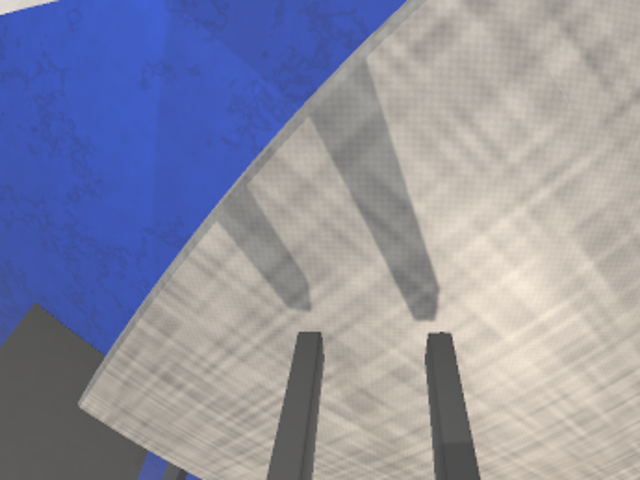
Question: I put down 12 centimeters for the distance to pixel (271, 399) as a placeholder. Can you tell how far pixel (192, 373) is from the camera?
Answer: ~16.7 centimeters

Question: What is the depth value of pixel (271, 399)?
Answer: ~16.8 centimeters

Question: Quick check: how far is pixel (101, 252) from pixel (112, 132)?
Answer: ~38.3 centimeters

